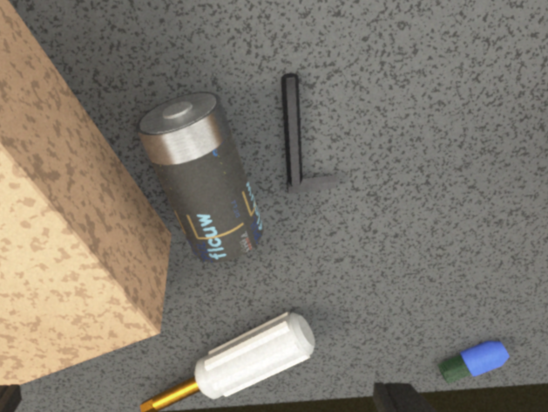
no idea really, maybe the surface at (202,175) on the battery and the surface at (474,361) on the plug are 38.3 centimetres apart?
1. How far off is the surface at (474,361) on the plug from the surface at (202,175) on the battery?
That's roughly 20.6 centimetres.
